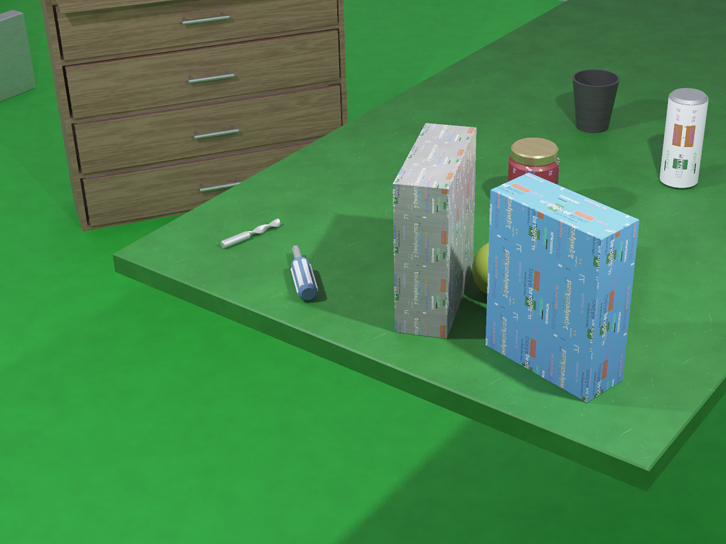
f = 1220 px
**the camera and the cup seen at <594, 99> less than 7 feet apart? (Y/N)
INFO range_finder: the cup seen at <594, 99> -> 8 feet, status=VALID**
N

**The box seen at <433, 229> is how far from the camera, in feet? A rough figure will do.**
6

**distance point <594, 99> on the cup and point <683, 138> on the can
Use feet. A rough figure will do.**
1

